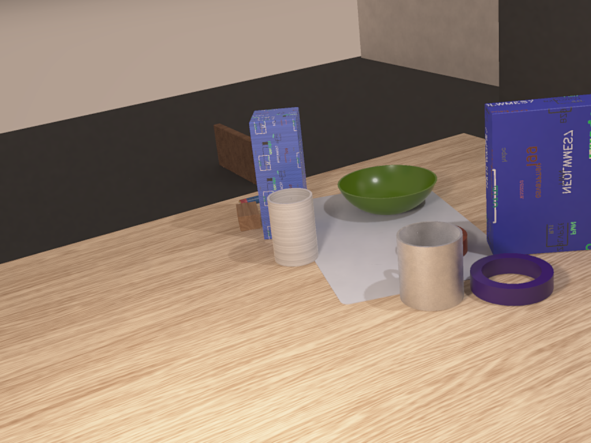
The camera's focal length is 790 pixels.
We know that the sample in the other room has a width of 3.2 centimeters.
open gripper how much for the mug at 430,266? About 8.1 centimeters.
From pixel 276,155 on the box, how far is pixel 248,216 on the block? About 14.1 centimeters.
